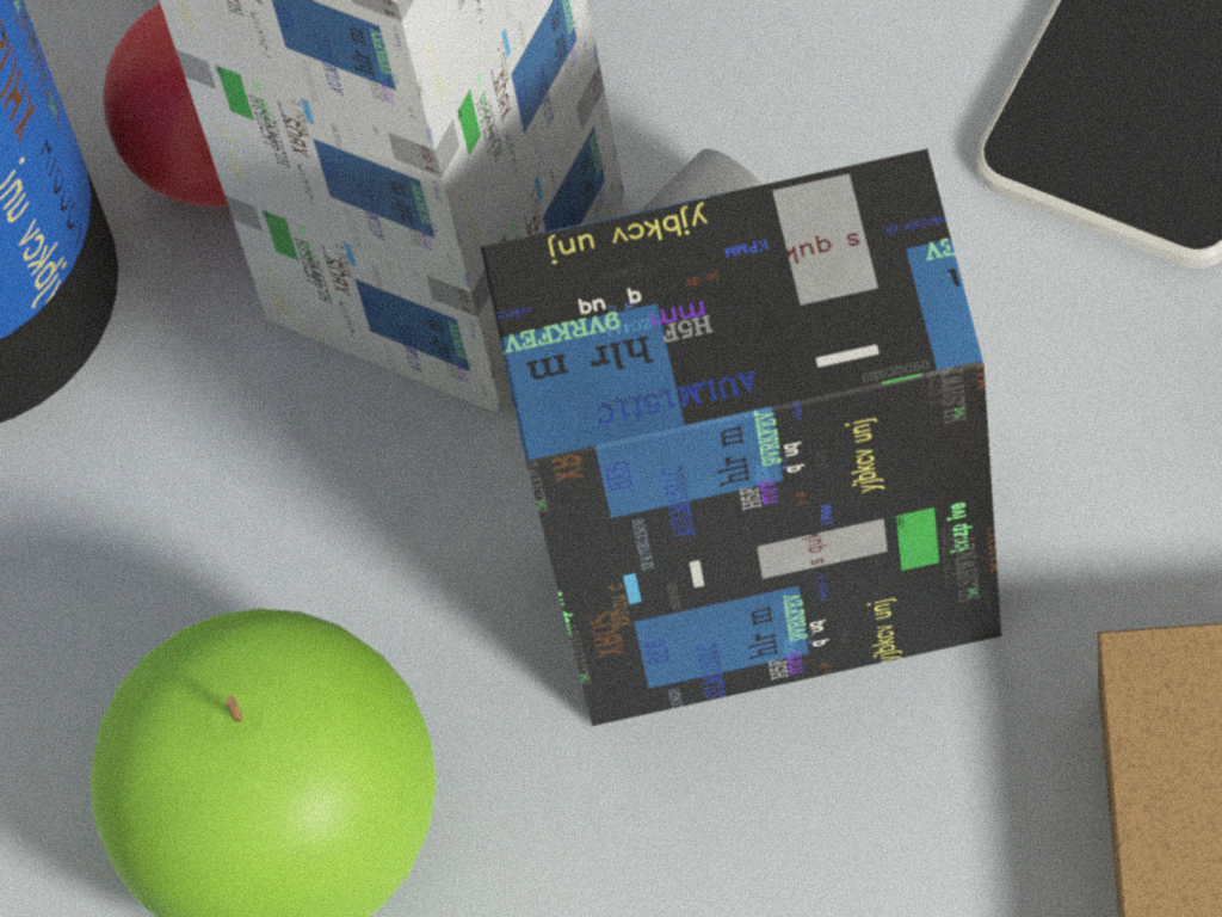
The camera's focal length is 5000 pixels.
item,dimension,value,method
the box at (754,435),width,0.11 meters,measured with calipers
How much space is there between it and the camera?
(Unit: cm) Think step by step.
Physical size ≈ 11.0 cm (given)
Endpoints: (532, 487), (984, 387)
Apparent size = √((984 - 532)² + (487 - 387)²) = 463 px
Depth = focal length · physical size / apparent size = 5000 · 11.0 / 463 = 118.8 cm
